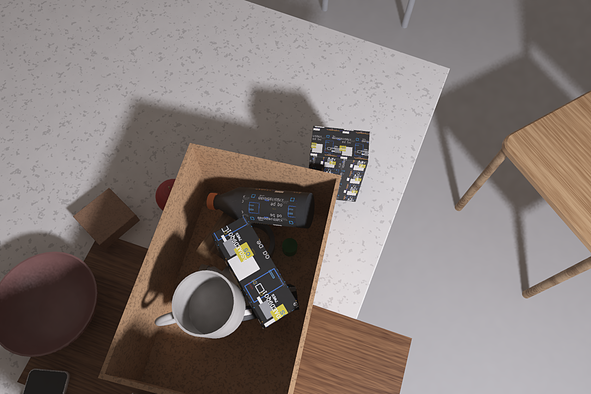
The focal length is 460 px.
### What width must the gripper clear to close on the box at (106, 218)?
84 millimeters.

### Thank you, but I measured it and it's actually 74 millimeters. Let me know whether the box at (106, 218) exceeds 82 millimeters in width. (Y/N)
N.

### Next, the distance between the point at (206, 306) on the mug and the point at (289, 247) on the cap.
180 millimeters.

